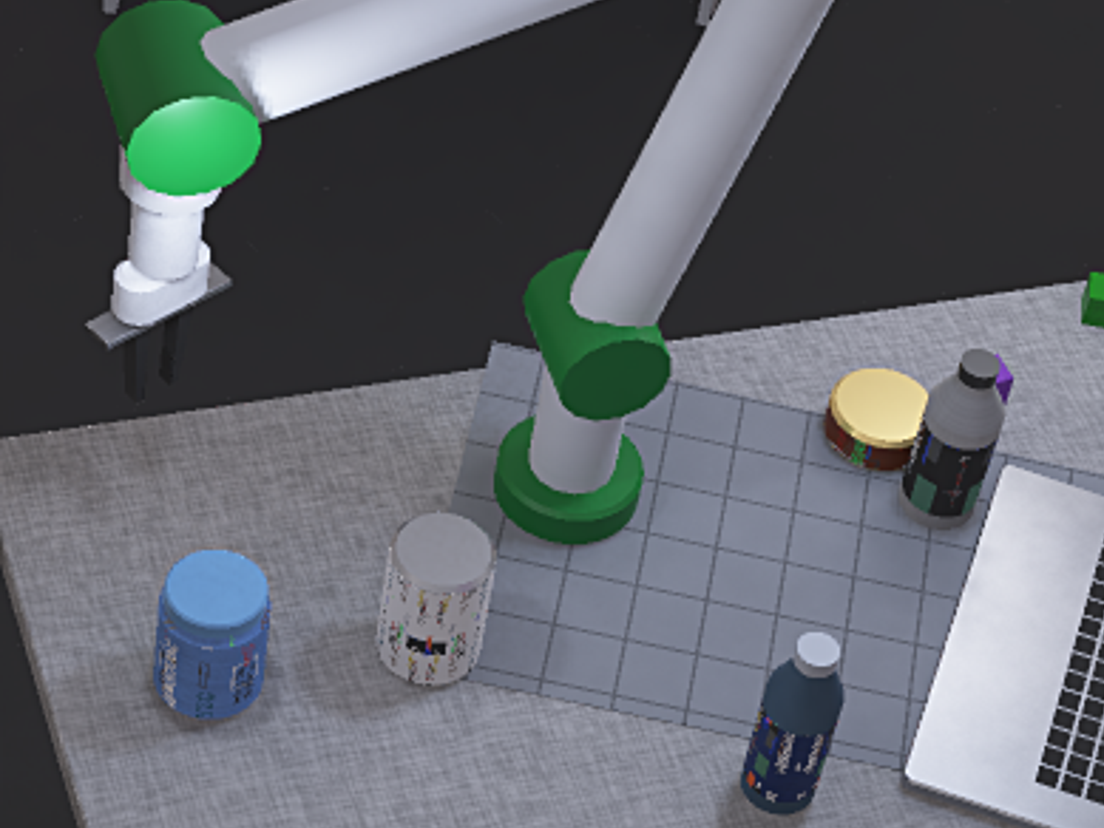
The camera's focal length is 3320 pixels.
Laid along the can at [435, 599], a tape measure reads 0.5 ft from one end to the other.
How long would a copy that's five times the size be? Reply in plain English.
That would be 2.5 ft.
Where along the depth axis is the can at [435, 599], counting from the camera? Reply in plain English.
The camera is 9.2 ft from the can at [435, 599].
